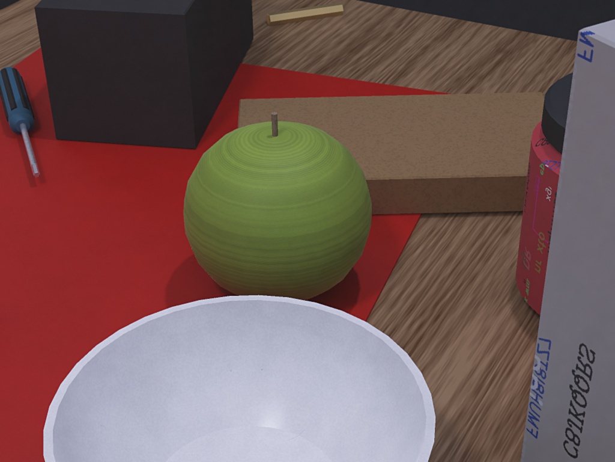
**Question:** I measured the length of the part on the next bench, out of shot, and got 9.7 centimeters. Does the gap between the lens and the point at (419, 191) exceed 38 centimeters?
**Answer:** yes

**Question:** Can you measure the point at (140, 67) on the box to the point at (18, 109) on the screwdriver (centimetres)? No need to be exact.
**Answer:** I get 8 centimeters.

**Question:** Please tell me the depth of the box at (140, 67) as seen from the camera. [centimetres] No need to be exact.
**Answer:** That's 56 centimeters.

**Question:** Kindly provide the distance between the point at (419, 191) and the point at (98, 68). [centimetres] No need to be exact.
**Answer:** Around 19 centimeters.

